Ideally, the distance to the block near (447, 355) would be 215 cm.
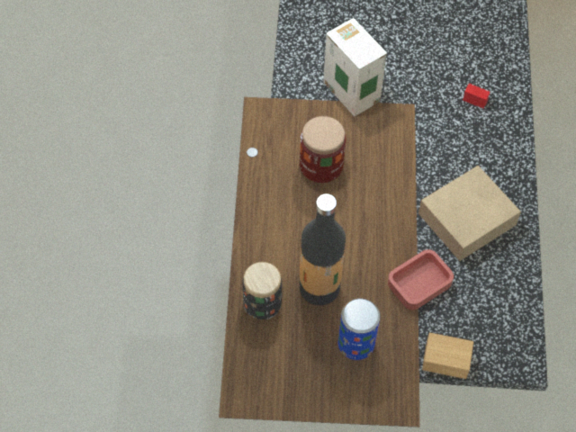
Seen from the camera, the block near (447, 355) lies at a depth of 198 cm.
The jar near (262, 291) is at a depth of 197 cm.
